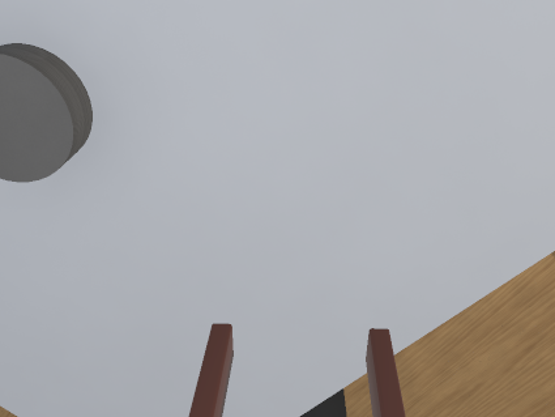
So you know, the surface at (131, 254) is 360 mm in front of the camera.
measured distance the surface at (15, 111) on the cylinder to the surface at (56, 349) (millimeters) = 191
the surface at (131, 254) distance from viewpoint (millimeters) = 360
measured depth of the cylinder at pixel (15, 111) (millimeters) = 289
